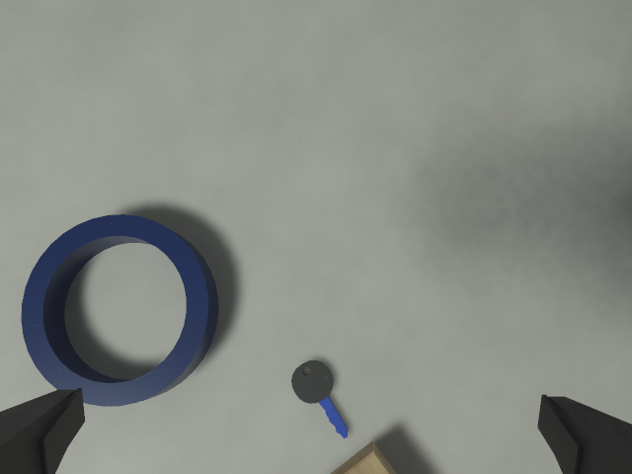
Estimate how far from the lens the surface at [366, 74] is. 345 mm.
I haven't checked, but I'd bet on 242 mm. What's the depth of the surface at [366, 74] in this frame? 345 mm.
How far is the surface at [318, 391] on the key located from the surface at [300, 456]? 35 mm.
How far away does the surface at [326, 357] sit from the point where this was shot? 320 mm.
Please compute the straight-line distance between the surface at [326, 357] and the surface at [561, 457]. 204 mm.
